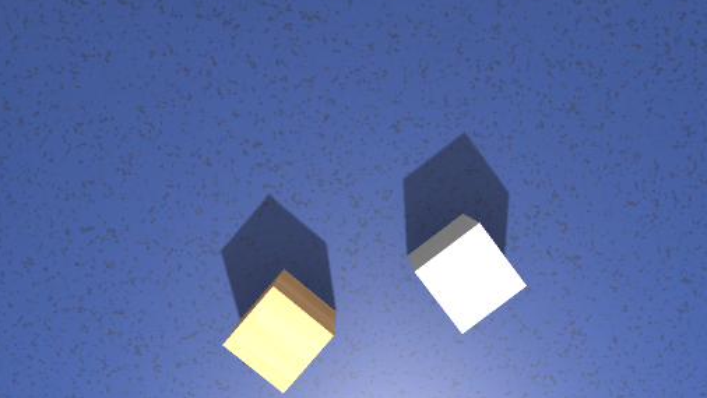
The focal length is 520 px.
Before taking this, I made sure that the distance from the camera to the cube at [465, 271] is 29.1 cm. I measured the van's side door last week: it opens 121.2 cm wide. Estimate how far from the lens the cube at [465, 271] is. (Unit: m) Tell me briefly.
The distance from the camera to the cube at [465, 271] is 0.291 metres.
